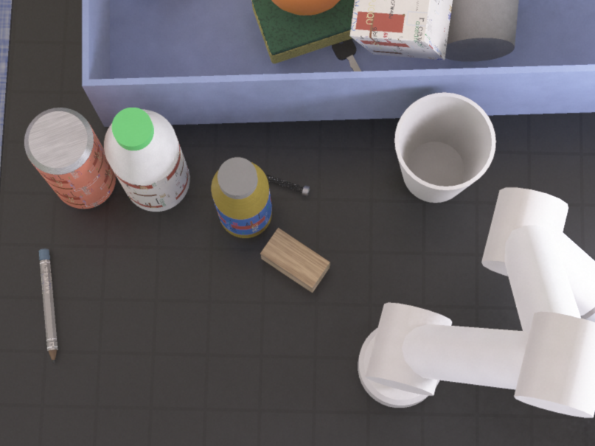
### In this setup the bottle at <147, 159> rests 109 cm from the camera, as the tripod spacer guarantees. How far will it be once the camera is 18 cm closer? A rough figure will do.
91 cm

